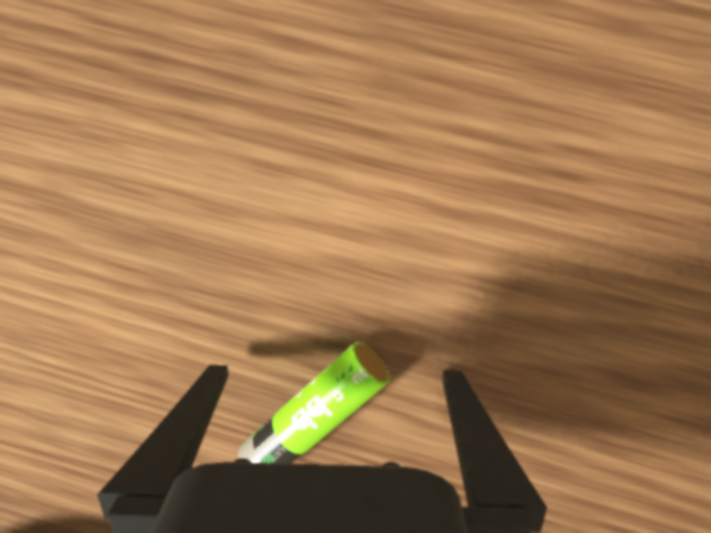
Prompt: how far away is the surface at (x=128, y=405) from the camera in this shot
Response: Around 20 centimetres.

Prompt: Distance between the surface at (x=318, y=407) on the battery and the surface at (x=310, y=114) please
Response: Around 10 centimetres.

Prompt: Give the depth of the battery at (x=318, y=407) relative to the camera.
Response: Close to 17 centimetres.

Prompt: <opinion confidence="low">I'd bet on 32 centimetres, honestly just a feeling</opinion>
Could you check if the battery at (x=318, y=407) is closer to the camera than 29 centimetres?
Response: Yes.

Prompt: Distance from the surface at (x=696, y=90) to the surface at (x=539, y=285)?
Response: The distance is about 7 centimetres.

